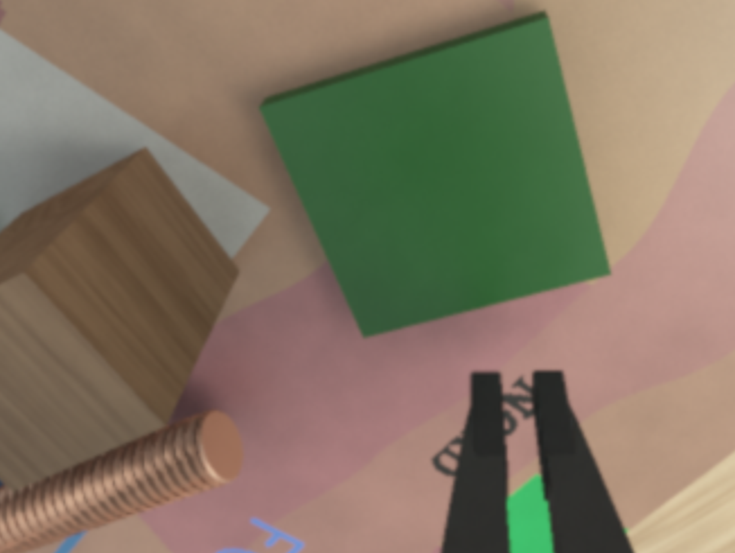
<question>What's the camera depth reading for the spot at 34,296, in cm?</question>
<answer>13.2 centimetres</answer>
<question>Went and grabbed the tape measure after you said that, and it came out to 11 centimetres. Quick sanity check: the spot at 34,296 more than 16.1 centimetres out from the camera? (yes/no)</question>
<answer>no</answer>
